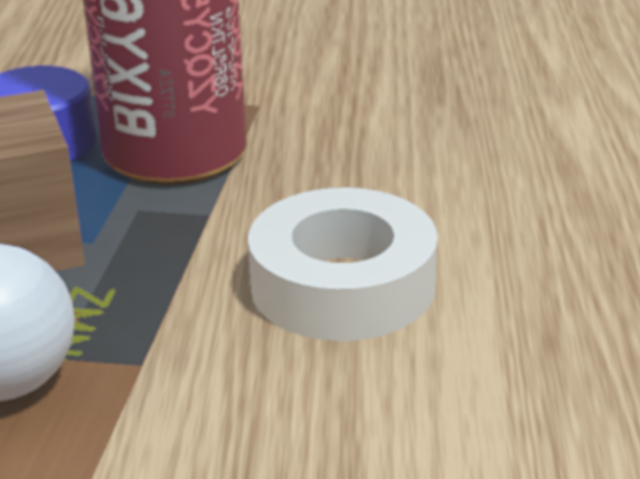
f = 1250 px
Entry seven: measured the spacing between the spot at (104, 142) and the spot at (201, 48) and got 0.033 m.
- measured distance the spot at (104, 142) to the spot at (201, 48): 0.033 m
